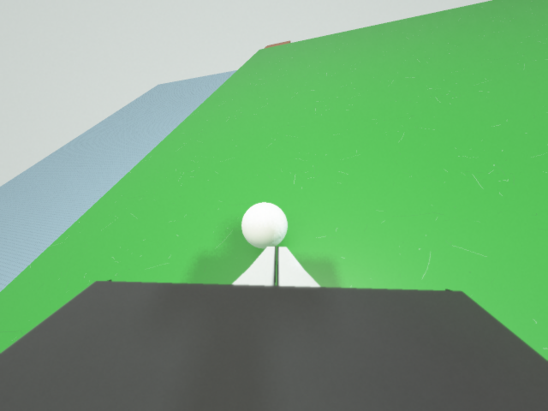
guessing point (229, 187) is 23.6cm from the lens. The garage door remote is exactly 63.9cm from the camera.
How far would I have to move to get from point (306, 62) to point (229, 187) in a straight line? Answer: 46.7cm.
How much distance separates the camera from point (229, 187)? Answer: 26.2cm.
